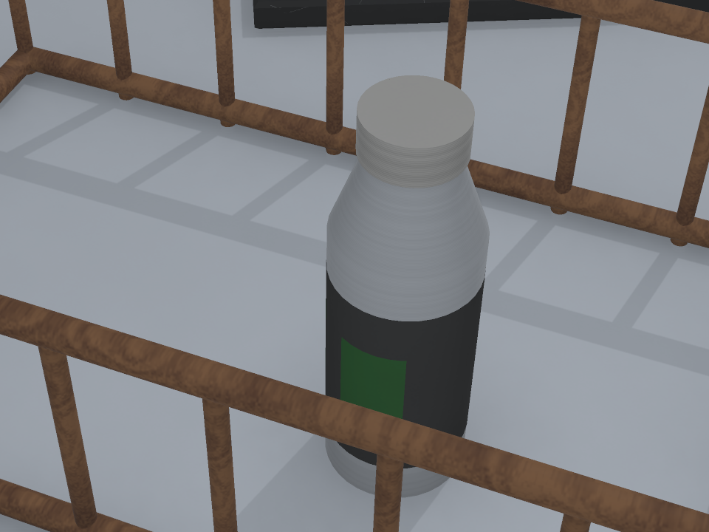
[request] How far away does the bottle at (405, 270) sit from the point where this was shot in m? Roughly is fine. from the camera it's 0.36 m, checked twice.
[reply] 0.36 m
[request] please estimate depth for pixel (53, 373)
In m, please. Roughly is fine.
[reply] 0.36 m
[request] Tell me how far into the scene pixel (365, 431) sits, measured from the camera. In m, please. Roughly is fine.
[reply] 0.32 m
